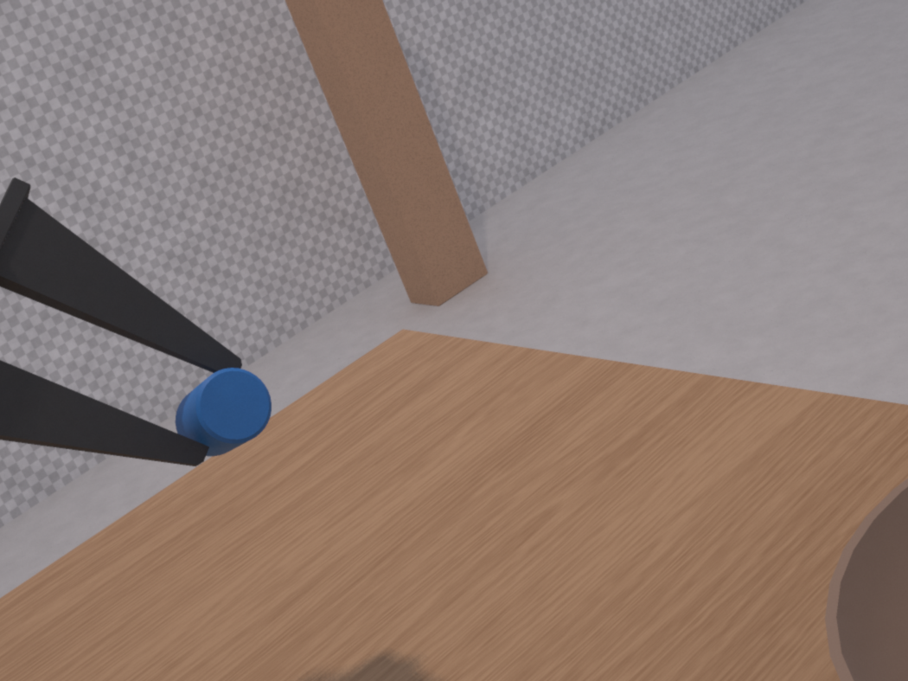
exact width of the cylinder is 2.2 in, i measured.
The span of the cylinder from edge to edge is 2.2 in.
